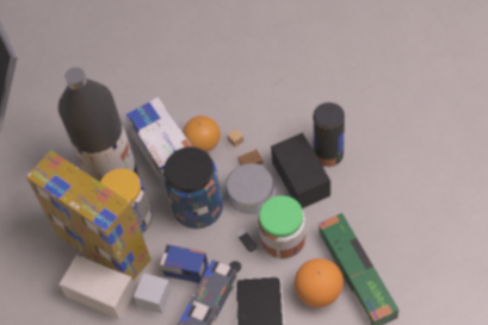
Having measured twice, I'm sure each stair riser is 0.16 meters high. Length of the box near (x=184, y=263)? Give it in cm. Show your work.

Distance from the camera ≈ 160.4 cm
Endpoints: (161, 259), (206, 268)
Apparent span = sqrt((206 - 161)^2 + (268 - 259)^2) = 46 px
Focal length ≈ 990 px
True span = distance from the camera * apparent span / focal length = 160.4 * 46 / 990 = 7.5 cm
